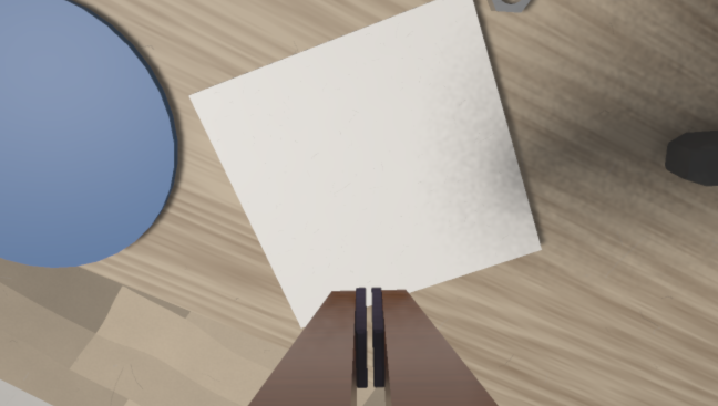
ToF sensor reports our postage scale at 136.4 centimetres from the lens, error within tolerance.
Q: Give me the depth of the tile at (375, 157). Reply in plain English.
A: Its depth is about 17.3 centimetres.
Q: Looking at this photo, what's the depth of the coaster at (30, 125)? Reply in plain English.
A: Roughly 16.9 centimetres from the viewpoint.
